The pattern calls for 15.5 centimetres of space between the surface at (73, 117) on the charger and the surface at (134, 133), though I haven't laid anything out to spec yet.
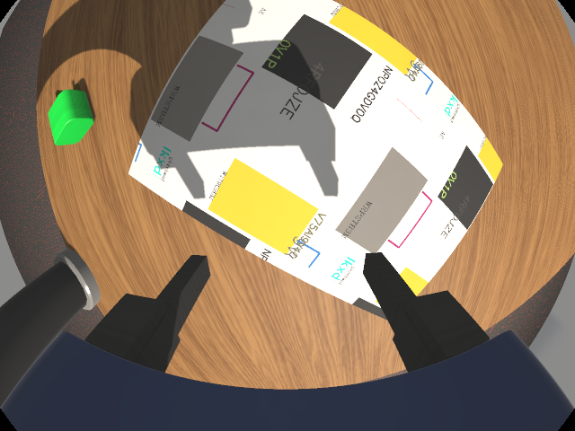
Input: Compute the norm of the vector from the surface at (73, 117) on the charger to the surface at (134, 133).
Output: About 6.6 centimetres.
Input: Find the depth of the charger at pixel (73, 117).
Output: About 10.3 centimetres.
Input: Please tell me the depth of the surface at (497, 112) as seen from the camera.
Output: About 12.3 centimetres.
